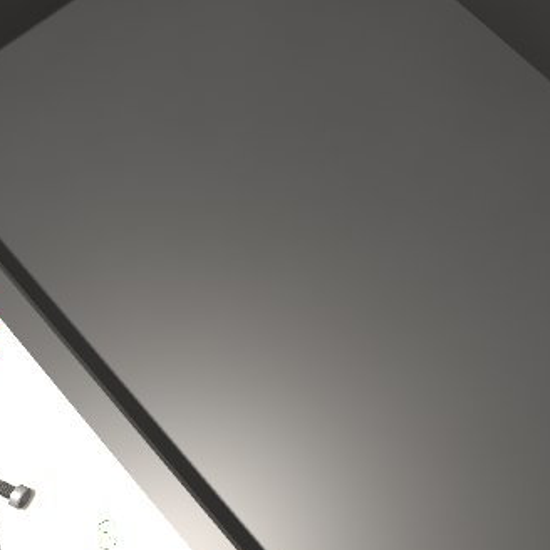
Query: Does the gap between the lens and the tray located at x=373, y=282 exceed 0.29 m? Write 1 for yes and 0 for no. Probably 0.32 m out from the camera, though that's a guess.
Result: 0
